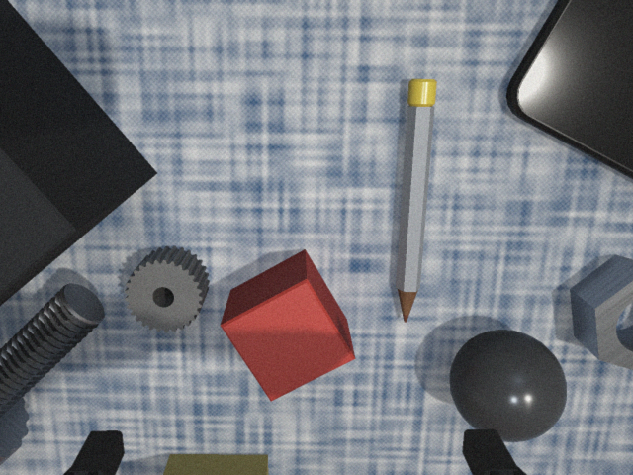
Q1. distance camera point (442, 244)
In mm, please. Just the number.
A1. 227

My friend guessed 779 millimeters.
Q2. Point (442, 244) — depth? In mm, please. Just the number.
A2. 227

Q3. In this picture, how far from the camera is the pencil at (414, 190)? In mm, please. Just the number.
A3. 211

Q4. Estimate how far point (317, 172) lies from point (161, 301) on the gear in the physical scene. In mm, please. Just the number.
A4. 80

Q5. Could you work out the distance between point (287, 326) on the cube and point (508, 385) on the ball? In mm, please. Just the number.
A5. 82

